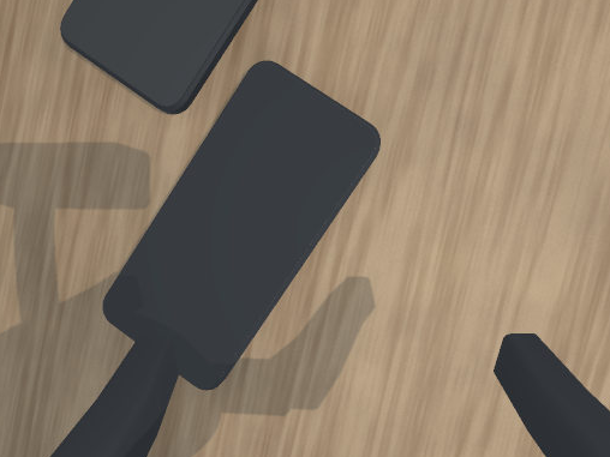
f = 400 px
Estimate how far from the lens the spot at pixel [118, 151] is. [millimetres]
199 mm
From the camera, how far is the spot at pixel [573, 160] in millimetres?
172 mm
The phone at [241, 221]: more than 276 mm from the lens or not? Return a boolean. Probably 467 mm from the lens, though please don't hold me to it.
False
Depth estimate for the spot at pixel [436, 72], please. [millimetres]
180 mm
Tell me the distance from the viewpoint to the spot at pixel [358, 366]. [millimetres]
182 mm
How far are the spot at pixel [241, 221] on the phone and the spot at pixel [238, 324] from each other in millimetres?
47 mm
